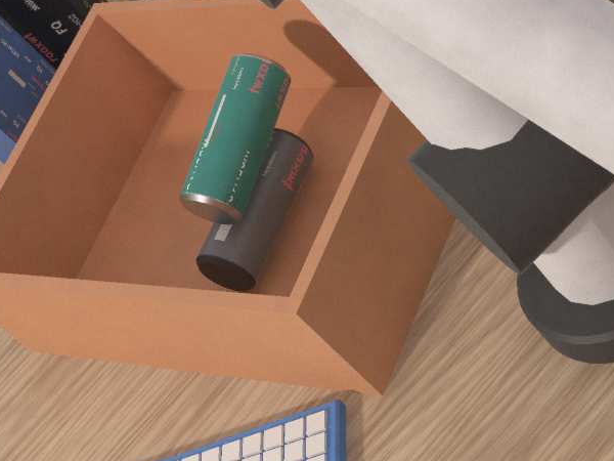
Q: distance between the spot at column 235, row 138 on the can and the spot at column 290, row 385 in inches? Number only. 7.9
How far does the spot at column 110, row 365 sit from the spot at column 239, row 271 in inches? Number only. 6.4
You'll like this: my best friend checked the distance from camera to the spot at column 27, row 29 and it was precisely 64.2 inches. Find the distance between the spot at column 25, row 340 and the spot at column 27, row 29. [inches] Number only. 13
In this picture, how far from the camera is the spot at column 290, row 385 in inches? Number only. 51.2
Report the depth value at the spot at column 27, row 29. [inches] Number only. 64.2
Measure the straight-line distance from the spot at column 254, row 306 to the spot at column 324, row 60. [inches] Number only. 12.7
